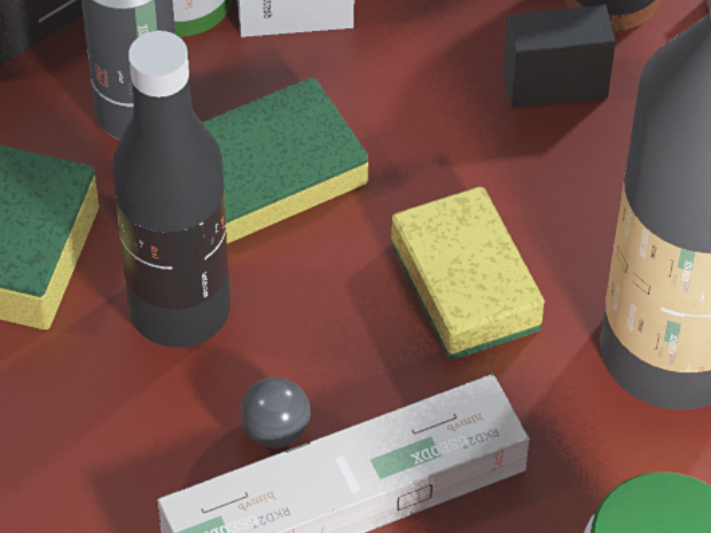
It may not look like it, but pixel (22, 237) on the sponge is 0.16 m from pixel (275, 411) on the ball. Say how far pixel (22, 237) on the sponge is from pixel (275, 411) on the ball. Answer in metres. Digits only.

0.16

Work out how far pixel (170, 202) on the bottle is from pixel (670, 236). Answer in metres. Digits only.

0.23

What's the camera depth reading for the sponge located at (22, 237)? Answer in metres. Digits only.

1.28

